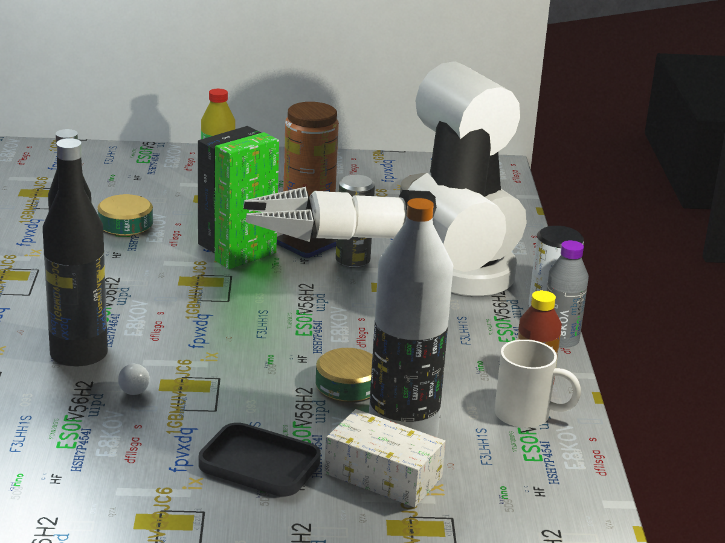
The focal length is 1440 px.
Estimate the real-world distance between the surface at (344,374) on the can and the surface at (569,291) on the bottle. Approx. 1 foot
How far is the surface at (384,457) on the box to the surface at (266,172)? Approx. 2 feet
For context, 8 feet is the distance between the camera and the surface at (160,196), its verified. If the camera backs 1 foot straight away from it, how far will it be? 9 feet
